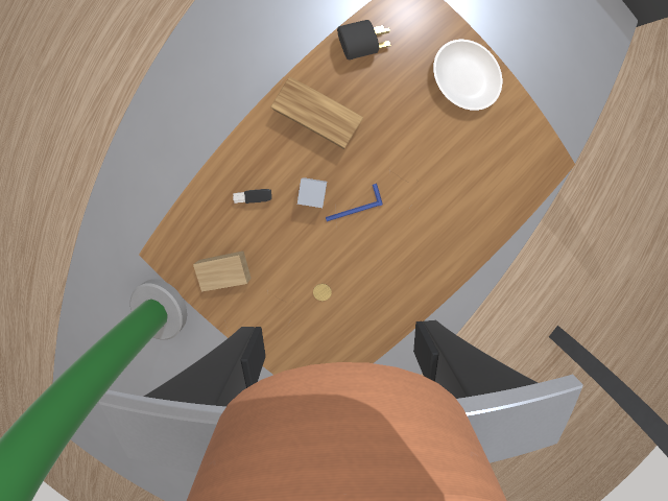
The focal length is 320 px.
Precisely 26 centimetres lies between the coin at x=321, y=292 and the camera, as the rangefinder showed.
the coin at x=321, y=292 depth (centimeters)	26
